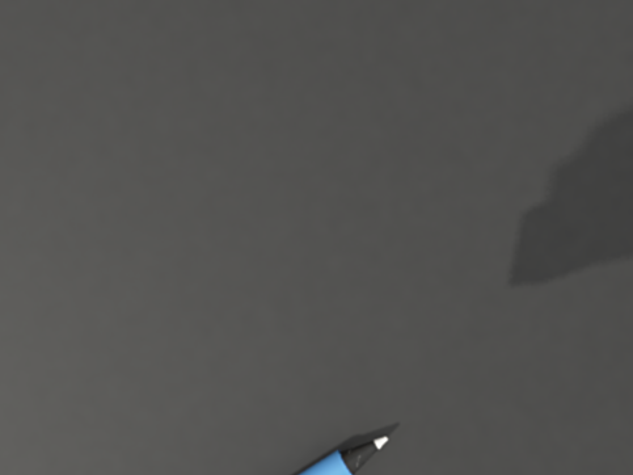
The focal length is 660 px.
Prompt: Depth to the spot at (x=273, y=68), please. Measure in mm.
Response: It's 199mm away.

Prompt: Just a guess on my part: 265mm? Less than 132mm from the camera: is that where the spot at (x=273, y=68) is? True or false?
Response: false

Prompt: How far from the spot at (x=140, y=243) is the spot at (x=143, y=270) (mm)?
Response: Looks like 8mm.

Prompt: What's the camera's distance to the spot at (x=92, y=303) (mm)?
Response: The camera is 203mm from the spot at (x=92, y=303).

